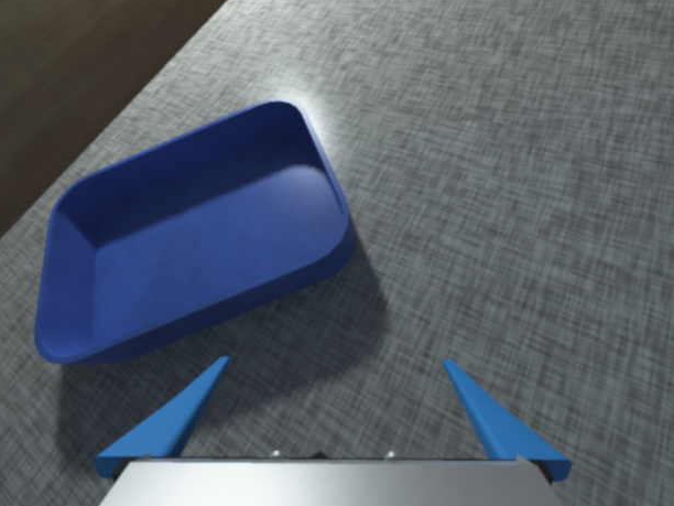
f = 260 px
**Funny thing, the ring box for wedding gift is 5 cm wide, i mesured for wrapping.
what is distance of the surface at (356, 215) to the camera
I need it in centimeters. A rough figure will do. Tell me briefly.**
I'd estimate 23 cm.

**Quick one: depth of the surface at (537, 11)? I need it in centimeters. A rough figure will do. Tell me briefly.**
The surface at (537, 11) sits about 27 cm away.

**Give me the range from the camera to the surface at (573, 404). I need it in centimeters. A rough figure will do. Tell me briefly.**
Close to 15 cm.

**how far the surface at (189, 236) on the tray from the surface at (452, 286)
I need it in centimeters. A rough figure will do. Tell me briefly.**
The distance is about 23 cm.

